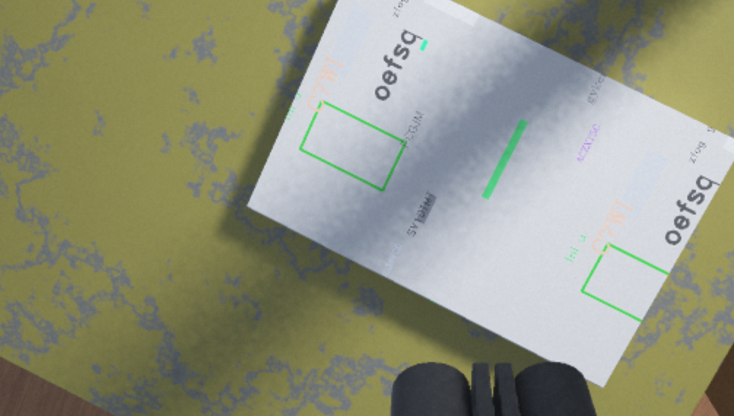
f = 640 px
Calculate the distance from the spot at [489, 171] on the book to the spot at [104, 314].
approx. 28.5 centimetres
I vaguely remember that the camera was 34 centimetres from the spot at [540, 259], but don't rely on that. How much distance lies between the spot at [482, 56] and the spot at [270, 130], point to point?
approx. 14.7 centimetres
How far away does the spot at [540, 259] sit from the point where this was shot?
approx. 36.1 centimetres
